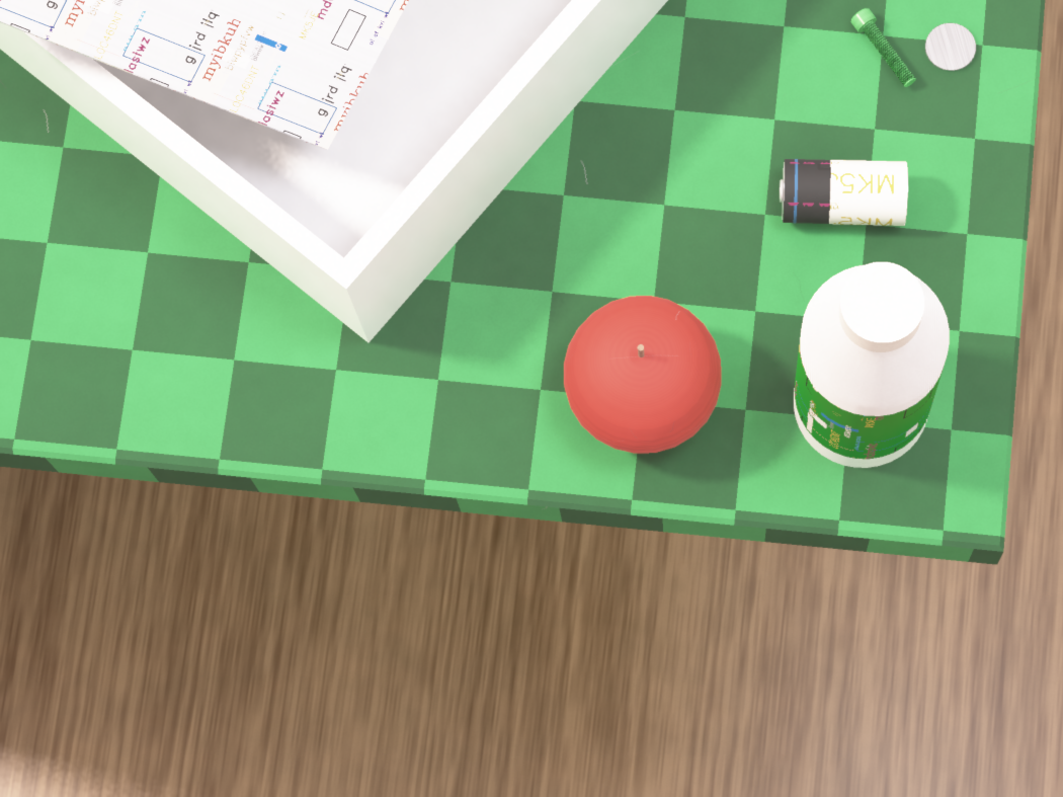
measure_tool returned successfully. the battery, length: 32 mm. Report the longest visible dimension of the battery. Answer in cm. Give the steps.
Real size ~ 3.2 cm, as given
So the length is 3.2 cm.
